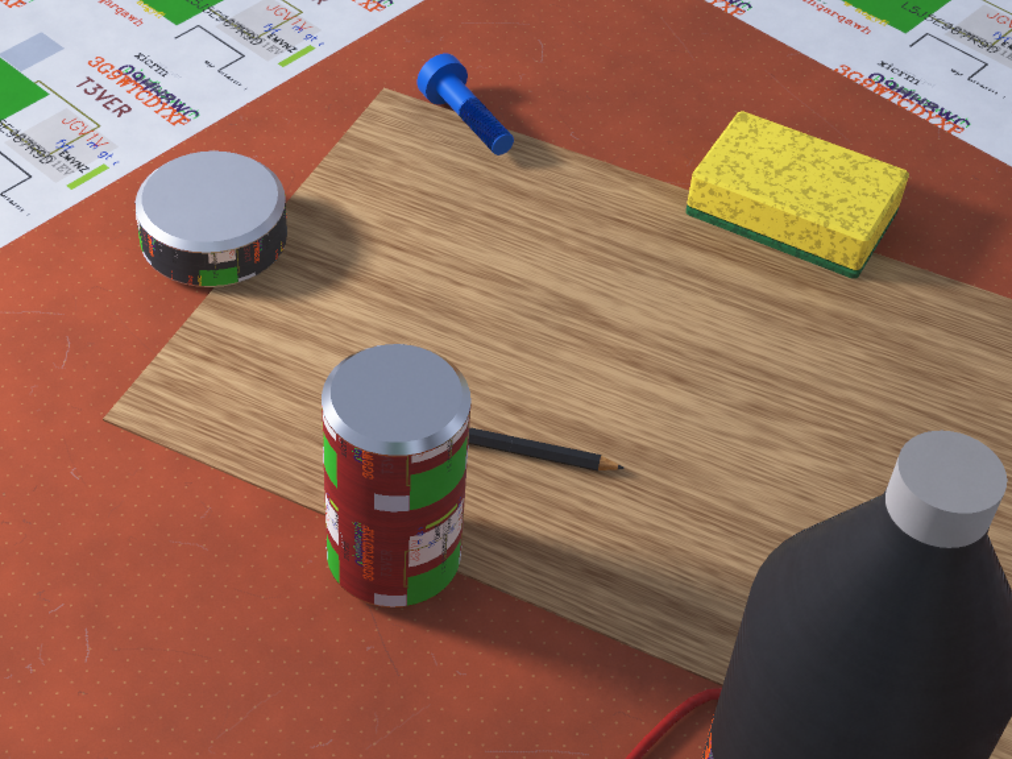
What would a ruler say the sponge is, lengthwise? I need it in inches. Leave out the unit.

4.4

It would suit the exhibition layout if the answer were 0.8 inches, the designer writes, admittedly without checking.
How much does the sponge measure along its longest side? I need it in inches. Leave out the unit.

4.4

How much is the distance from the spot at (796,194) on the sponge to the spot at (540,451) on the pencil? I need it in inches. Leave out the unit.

9.1

